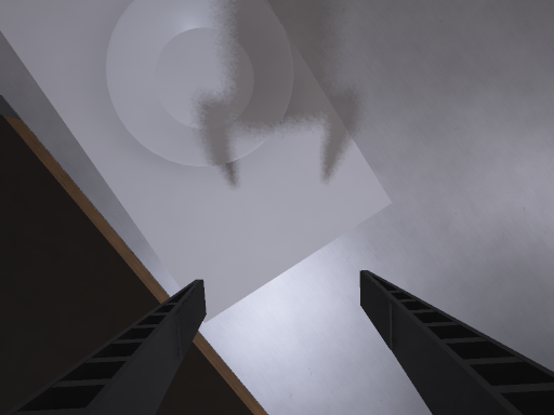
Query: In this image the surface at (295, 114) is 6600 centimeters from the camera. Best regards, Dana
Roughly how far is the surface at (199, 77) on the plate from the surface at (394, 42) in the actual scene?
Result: ~17.8 centimeters
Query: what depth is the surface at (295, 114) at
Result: About 25.4 centimeters, going by the photo. Is 6600 centimeters a typo?
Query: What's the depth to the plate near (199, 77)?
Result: ~24.6 centimeters
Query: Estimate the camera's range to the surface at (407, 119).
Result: ~25.7 centimeters
